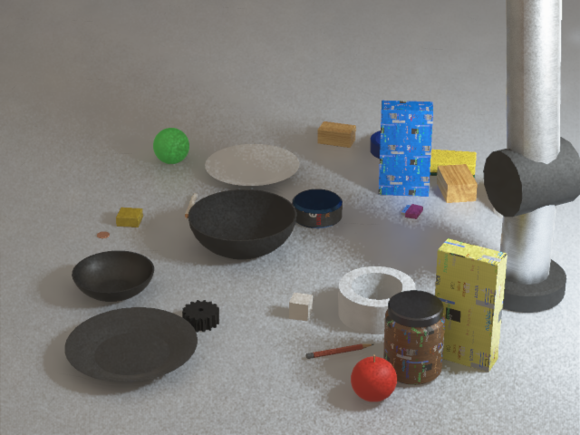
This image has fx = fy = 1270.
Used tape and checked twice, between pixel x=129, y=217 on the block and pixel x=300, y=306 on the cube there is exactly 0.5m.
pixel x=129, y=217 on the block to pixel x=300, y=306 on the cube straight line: 0.5m.
